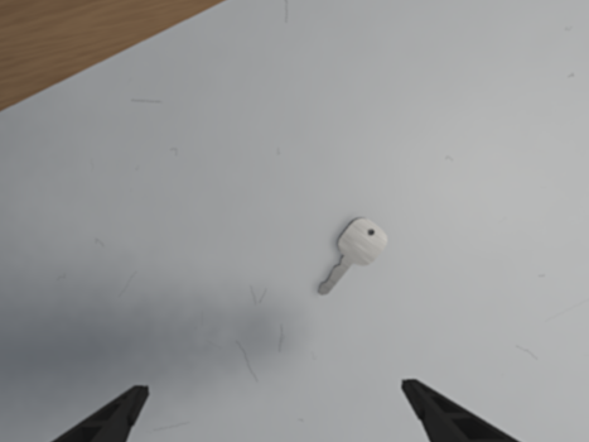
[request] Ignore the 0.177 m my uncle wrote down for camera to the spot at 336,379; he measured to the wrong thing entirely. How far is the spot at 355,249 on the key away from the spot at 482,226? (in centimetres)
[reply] approximately 7.5 cm
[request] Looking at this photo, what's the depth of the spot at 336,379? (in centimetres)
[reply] approximately 23.3 cm
